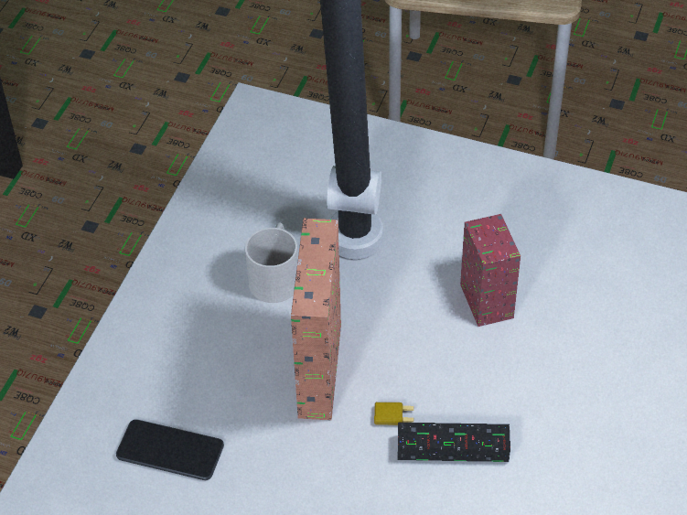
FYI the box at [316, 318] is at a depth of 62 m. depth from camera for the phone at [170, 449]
About 2.43 m.

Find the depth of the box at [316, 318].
That 62 m doesn't fit this picture. I'd estimate 2.27 m.

